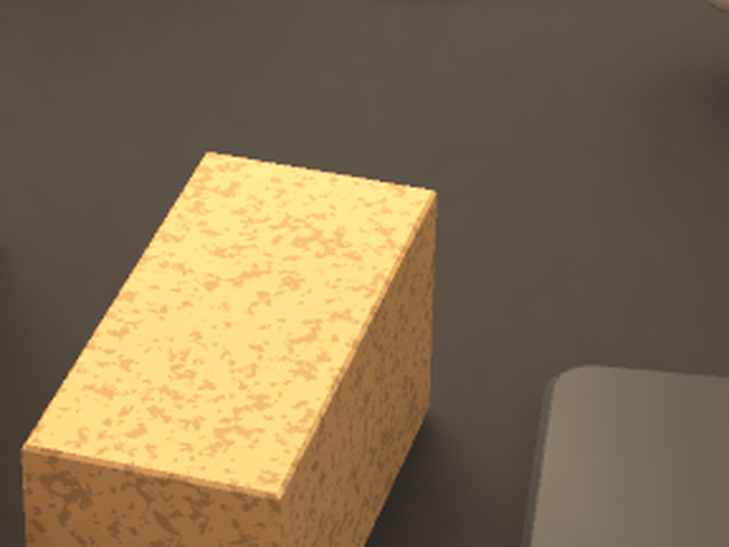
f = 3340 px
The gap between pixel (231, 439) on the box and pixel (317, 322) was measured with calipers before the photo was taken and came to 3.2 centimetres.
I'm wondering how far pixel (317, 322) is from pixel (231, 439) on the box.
Based on your figure, 3.2 centimetres.
